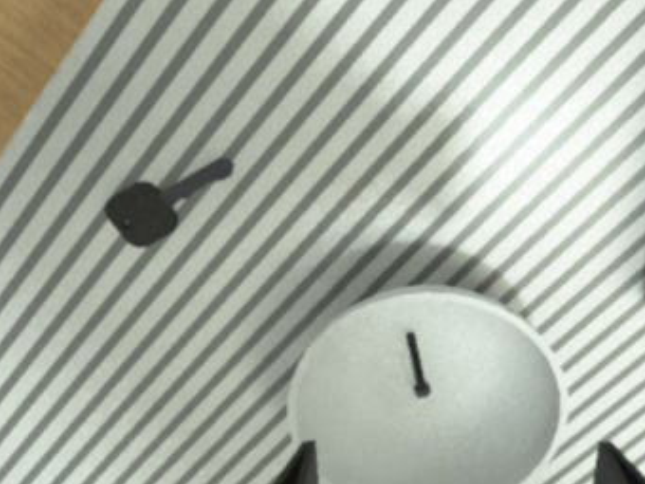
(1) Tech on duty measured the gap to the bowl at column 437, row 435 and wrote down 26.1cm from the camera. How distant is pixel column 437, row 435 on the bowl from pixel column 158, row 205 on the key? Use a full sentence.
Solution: Taking depth into account, pixel column 158, row 205 on the key and pixel column 437, row 435 on the bowl are 15.3cm apart.
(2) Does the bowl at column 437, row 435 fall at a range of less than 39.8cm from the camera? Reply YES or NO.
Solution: YES
